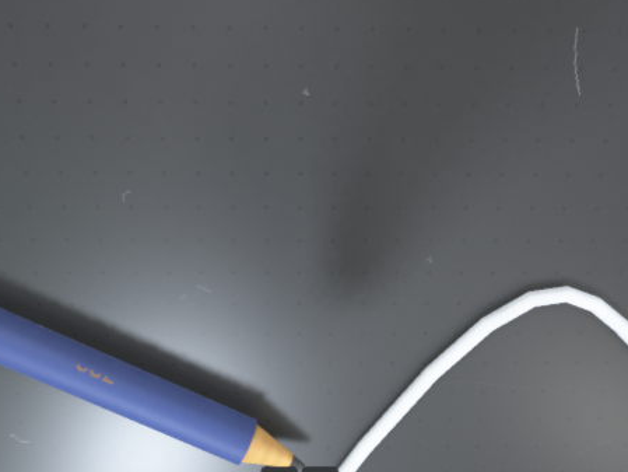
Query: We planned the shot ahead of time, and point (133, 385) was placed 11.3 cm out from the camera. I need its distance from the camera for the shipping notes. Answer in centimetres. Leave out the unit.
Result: 11.3
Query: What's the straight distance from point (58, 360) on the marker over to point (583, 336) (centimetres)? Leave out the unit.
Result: 11.7
